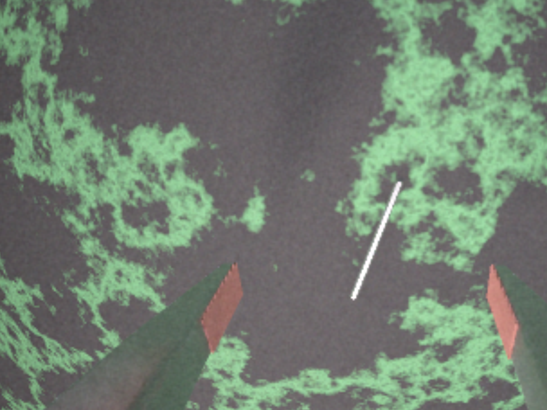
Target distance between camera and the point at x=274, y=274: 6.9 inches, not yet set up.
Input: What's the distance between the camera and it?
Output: 7.9 inches
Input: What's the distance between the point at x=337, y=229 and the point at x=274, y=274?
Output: 1.6 inches
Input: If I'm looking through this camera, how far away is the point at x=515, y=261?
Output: 6.5 inches
